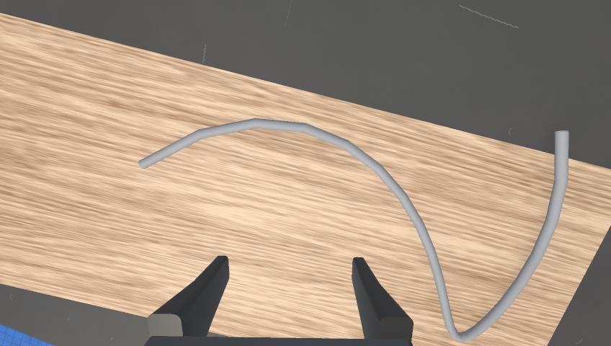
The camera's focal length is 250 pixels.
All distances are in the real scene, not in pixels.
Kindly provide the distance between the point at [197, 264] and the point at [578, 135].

289 mm

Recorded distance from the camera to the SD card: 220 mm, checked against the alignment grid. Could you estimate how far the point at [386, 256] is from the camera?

194 mm

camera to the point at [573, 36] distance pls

161 mm

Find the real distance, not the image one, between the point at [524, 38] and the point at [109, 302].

359 mm

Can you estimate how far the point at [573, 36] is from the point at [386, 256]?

188 mm

